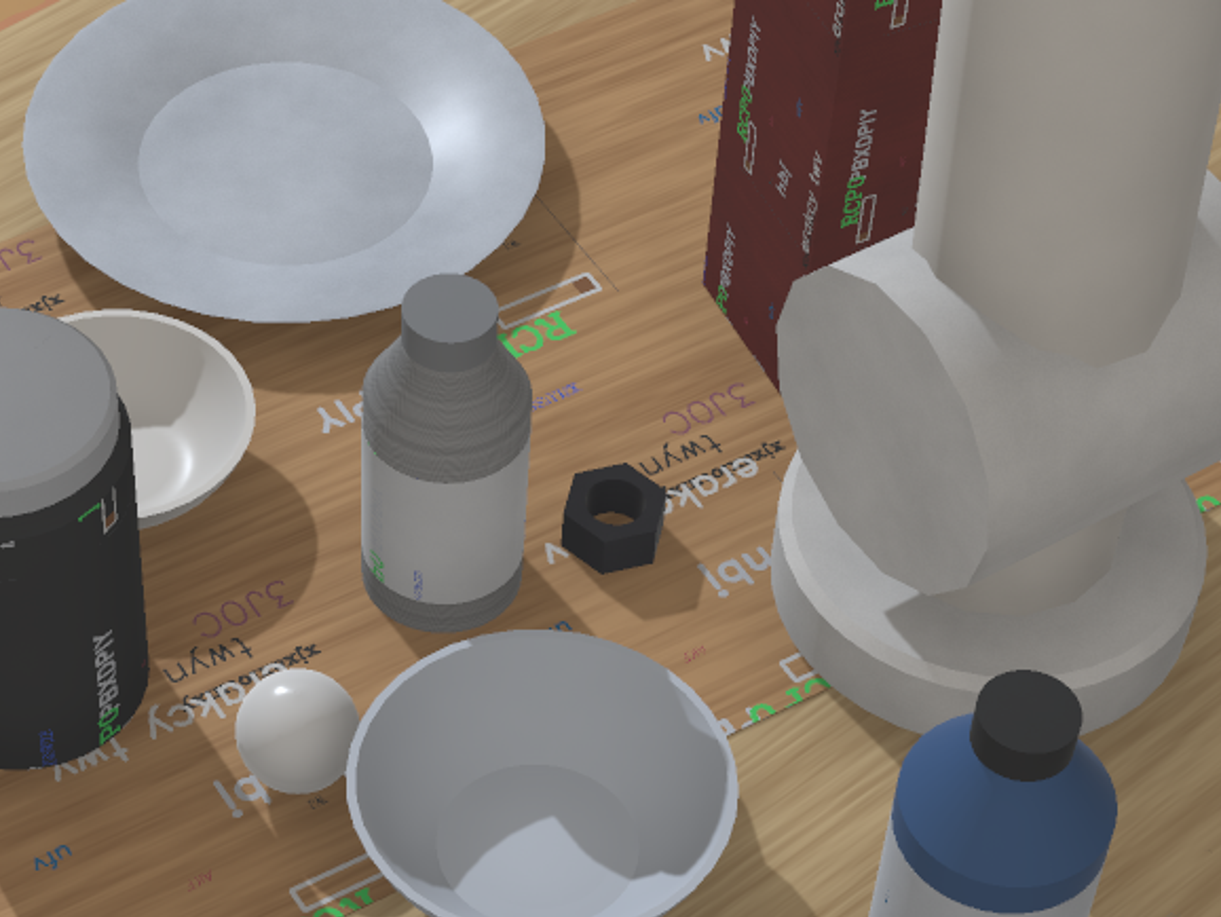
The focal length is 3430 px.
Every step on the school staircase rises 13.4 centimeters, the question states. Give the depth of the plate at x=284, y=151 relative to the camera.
127.2 centimeters.
